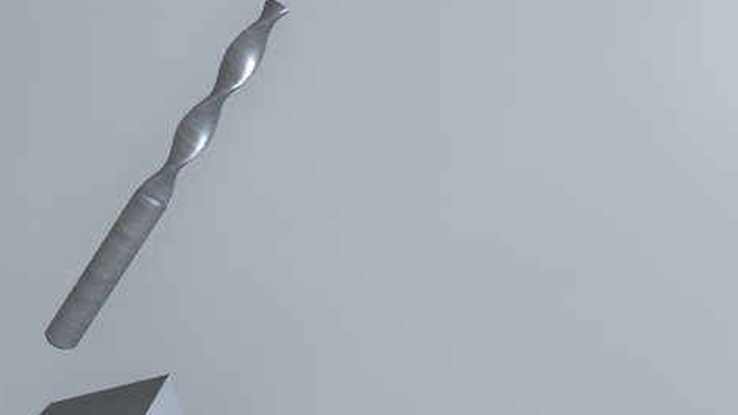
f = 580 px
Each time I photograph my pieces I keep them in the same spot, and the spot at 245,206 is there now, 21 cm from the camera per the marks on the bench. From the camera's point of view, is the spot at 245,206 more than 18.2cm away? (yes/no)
Yes.
